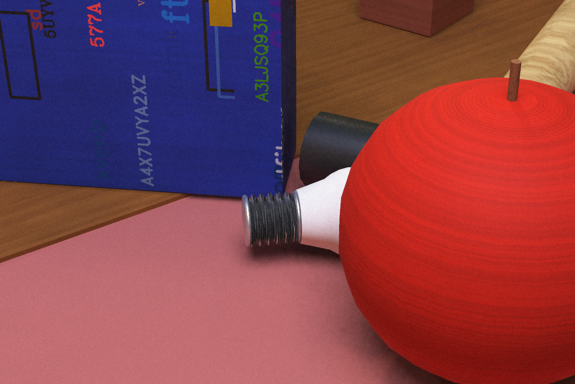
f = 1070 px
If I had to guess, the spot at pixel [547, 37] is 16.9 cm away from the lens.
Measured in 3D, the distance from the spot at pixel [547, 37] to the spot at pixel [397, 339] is 19.9 cm.
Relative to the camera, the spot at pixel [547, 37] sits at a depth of 42.5 cm.
